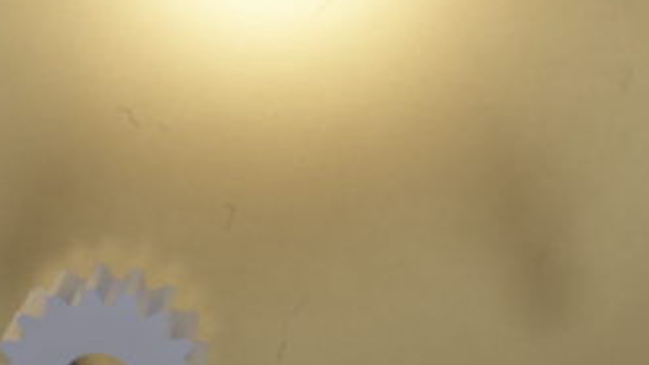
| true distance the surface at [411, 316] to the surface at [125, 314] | 4 cm |
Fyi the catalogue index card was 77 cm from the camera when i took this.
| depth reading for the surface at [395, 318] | 14 cm |
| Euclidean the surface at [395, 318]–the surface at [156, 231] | 3 cm |
